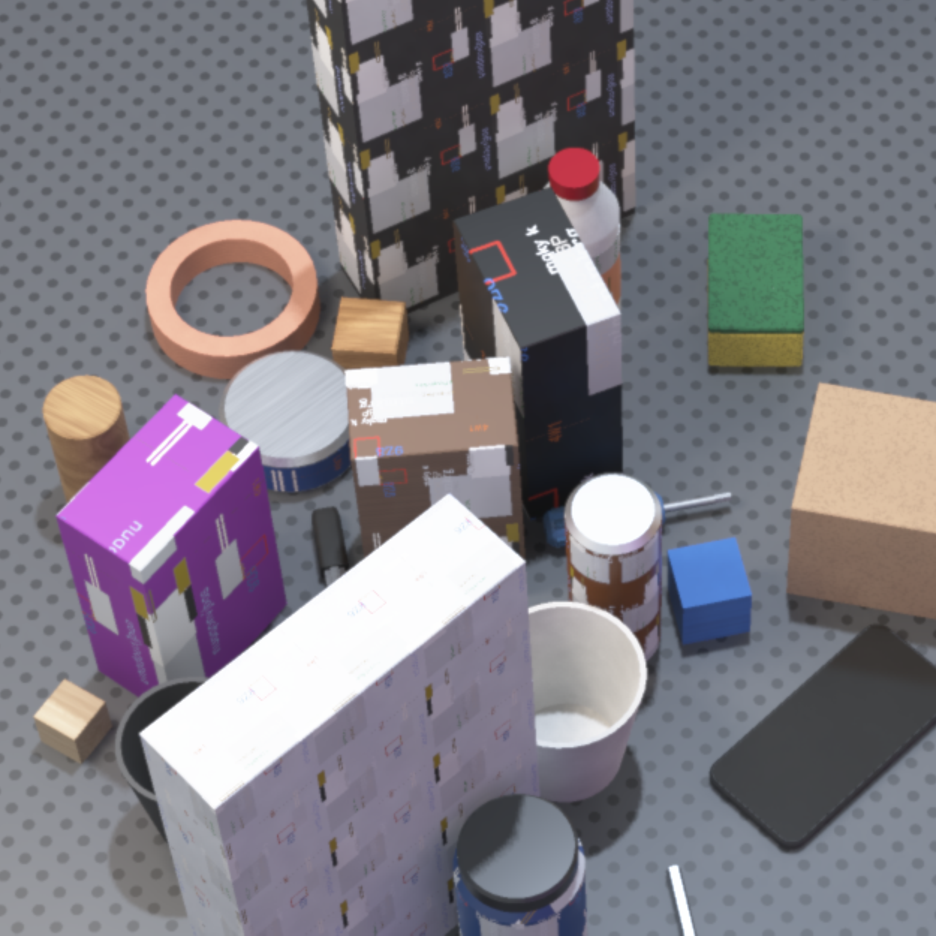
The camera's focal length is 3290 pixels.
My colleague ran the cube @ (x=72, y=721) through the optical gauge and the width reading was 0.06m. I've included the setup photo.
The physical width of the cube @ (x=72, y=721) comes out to 0.06m.
